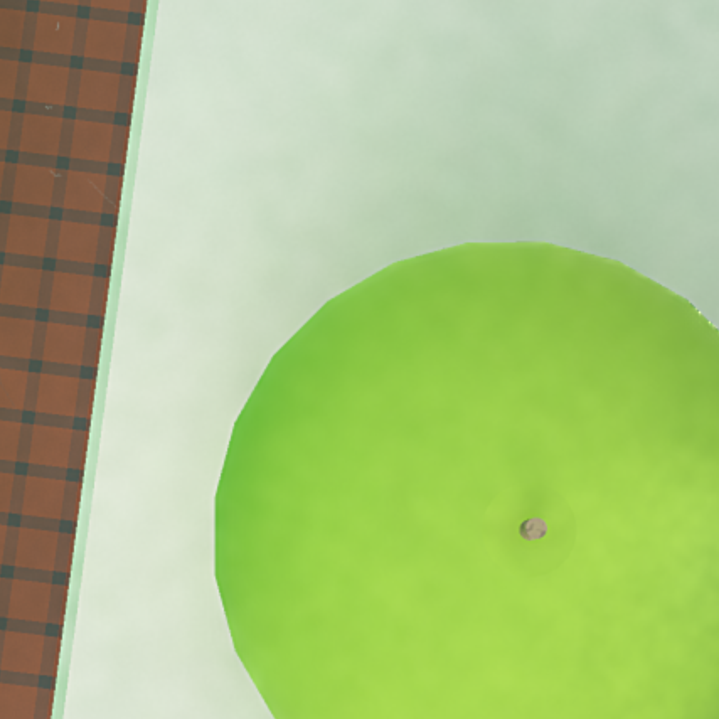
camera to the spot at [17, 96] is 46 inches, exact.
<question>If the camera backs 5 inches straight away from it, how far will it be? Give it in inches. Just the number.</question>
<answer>51</answer>
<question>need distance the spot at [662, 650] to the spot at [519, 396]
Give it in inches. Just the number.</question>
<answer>1.4</answer>
